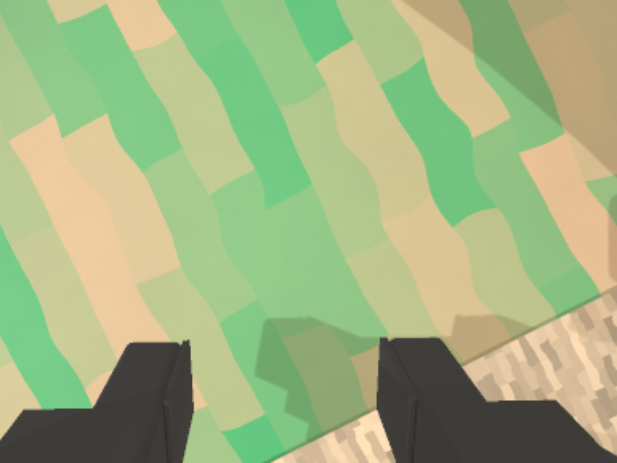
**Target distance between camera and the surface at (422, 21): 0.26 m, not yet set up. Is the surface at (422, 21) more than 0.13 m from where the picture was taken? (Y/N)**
Y

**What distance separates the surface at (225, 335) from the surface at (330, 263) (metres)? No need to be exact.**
roughly 0.04 m

